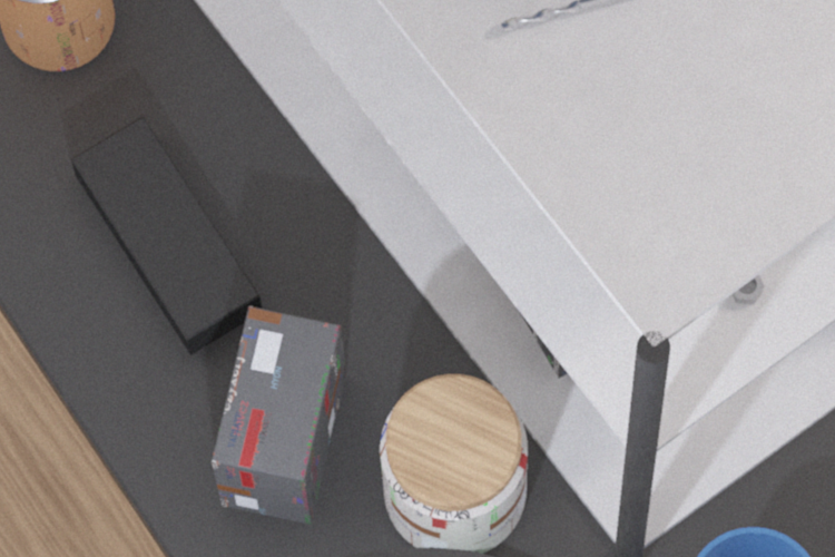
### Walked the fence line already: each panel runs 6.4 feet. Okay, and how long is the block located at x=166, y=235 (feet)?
approximately 0.4 feet

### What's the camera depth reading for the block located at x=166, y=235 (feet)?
approximately 8.4 feet

